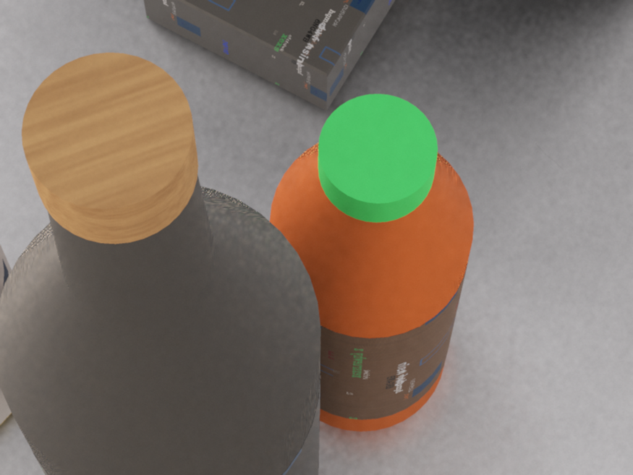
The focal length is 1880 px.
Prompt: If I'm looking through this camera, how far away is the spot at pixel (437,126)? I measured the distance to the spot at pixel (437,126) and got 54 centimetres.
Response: 54 centimetres

